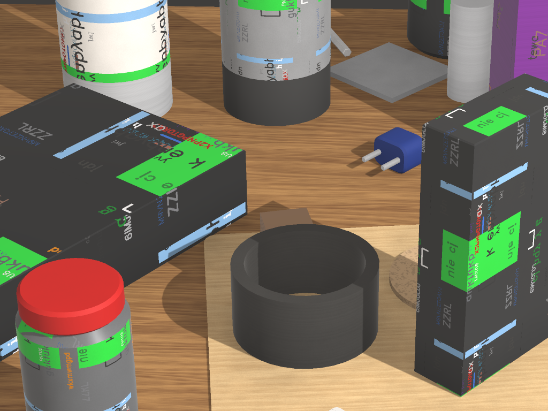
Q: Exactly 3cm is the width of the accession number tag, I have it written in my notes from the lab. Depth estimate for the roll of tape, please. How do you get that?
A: Real size: about 9.1 cm
Endpoints: (231, 296), (378, 296)
Size in pixels = 378 - 231 = 147 px
Focal length: about 1540 px
Depth = focal length * real size / size in pixels = 1540 * 9.1 / 147 = 95.3 cm
